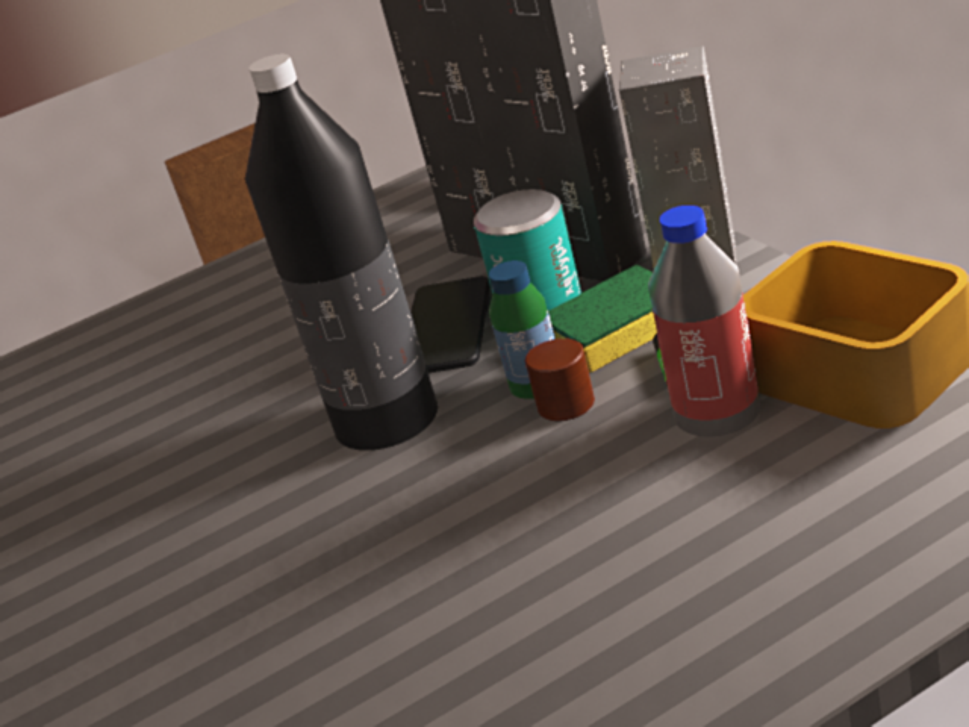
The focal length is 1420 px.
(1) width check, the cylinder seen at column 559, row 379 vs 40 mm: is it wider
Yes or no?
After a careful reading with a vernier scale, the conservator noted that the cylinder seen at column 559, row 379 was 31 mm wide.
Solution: no
